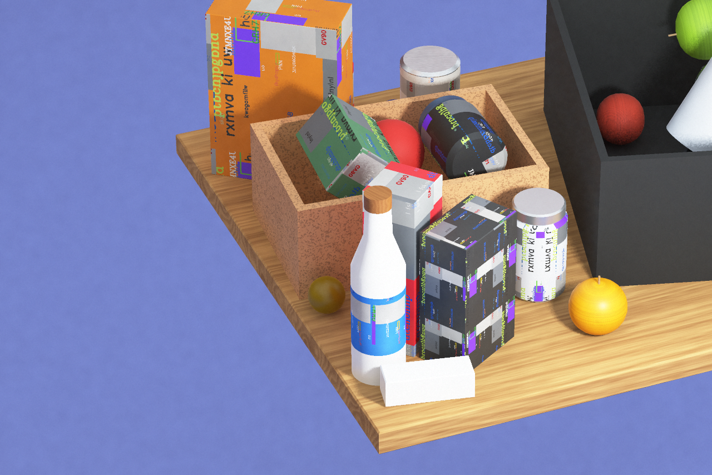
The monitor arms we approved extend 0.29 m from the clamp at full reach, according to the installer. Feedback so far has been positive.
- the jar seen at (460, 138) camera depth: 3.42 m.
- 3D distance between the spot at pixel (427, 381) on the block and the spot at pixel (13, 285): 1.88 m.
